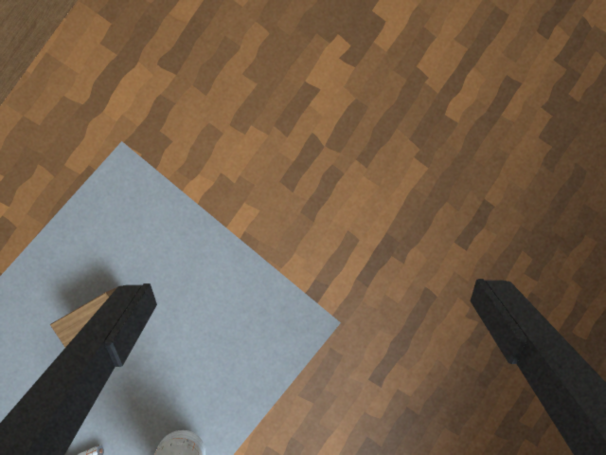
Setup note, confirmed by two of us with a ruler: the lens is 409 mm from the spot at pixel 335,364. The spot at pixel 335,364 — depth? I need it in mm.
409 mm.
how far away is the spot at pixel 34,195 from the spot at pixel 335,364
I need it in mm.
397 mm.
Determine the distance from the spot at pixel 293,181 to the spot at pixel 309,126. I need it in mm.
69 mm.
